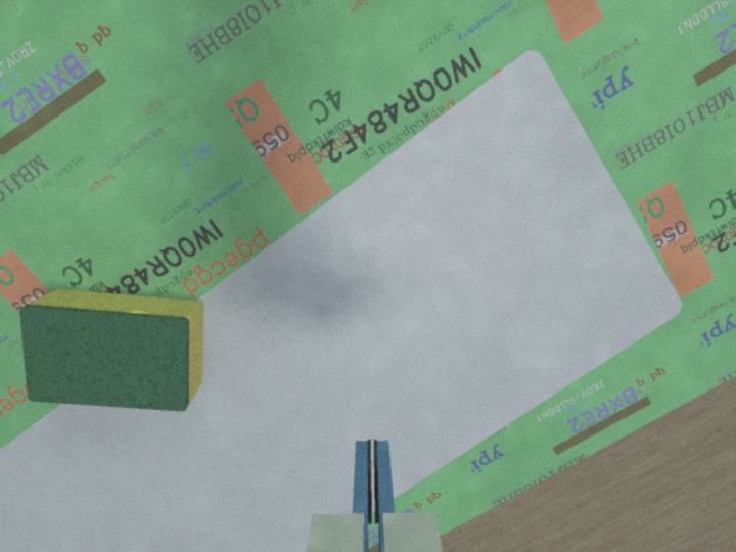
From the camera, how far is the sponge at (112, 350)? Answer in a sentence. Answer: The camera is separated from the sponge at (112, 350) by 26.7 centimetres.
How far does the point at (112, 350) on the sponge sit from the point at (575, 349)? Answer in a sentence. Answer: From the point at (112, 350) on the sponge to the point at (575, 349) it is 29.5 centimetres.
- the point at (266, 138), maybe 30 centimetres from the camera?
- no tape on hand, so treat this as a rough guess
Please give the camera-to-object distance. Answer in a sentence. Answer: The point at (266, 138) is at a depth of 27.5 centimetres.
